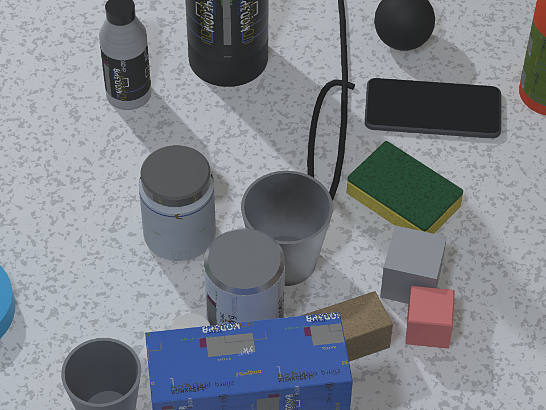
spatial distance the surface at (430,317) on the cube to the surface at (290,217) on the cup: 18 cm
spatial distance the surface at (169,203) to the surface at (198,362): 27.3 cm
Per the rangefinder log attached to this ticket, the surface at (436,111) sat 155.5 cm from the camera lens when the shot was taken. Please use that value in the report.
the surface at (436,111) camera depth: 155.5 cm
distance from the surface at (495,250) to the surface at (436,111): 17.4 cm
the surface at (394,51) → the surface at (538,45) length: 17.5 cm
